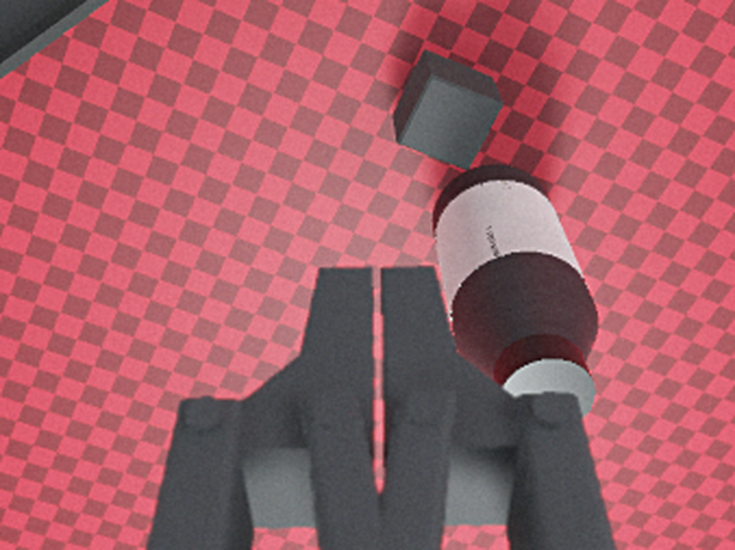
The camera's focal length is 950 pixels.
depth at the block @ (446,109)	336 mm
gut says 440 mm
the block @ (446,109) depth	336 mm
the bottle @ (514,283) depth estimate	313 mm
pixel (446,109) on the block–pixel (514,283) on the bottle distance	69 mm
